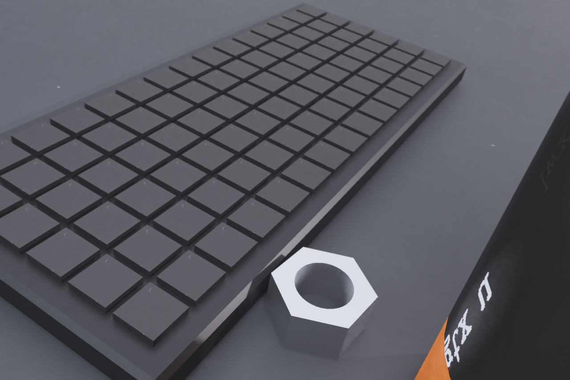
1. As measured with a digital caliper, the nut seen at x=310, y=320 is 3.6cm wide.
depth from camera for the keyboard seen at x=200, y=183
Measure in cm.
22.2cm
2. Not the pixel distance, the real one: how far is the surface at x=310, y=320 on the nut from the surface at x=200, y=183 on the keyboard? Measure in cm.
7.8cm
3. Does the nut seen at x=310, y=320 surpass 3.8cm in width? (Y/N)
N
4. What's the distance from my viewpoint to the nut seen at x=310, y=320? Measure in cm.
17.4cm
